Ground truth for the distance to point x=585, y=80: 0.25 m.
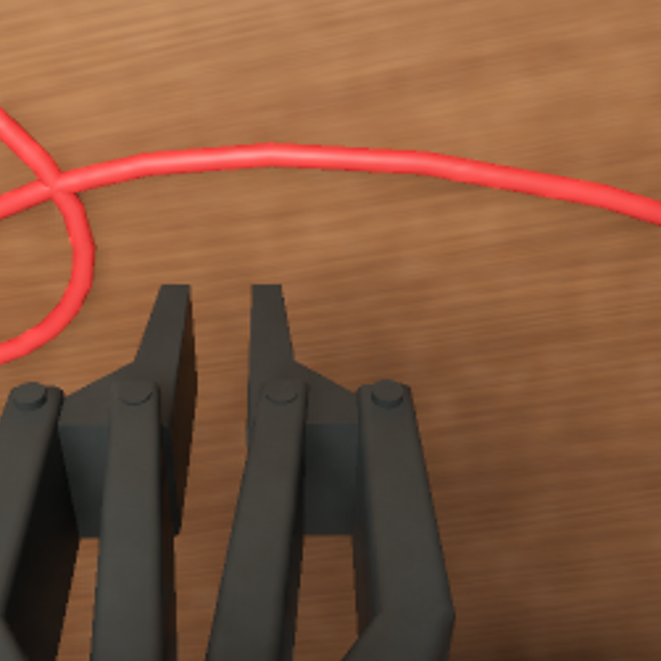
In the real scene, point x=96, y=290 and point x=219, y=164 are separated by 0.07 m, point to point.
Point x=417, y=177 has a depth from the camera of 0.27 m.
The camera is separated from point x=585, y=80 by 0.25 m.
